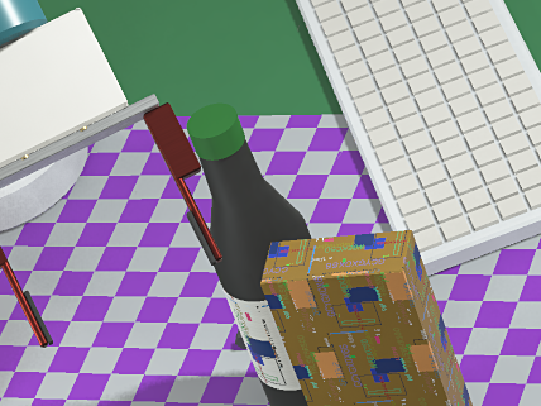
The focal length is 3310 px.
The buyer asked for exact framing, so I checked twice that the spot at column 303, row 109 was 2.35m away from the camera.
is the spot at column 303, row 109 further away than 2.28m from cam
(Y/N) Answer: Y
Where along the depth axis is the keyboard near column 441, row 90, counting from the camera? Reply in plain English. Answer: Depth: 2.3m.
